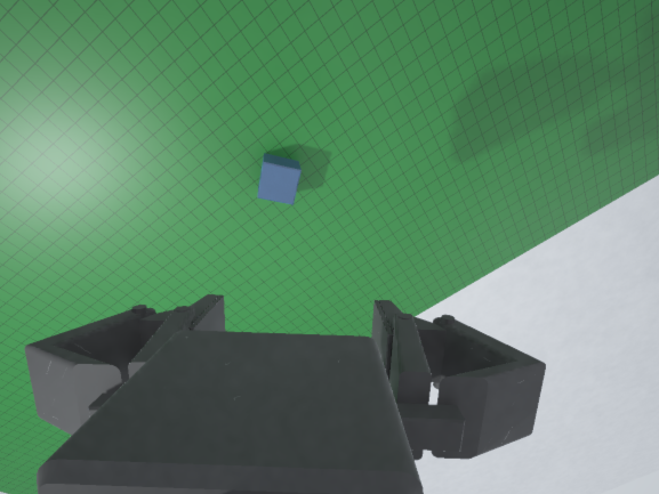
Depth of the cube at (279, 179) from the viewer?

Depth: 0.233 metres.

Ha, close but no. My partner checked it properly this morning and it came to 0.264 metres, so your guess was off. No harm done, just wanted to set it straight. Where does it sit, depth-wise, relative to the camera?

The stated value is 0.264 metres.

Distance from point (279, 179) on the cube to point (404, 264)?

0.182 metres

